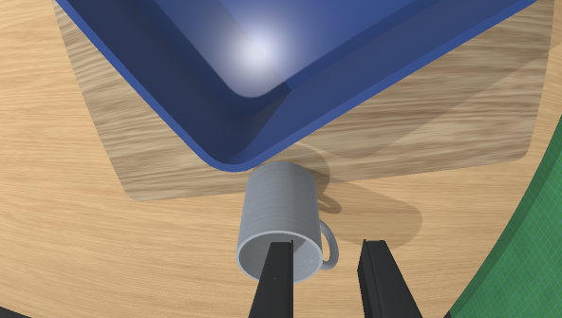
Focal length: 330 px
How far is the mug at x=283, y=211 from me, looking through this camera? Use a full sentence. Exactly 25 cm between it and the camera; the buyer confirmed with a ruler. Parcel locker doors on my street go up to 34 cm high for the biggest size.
The z-distance from the camera to the mug at x=283, y=211 is 25 cm.
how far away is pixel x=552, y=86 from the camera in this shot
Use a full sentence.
The range from the camera to pixel x=552, y=86 is 24.9 cm.
